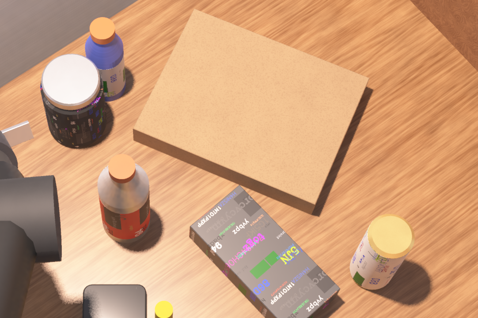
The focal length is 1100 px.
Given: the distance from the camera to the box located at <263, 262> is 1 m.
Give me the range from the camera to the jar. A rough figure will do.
1 m
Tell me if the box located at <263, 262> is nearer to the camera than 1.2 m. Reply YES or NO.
YES
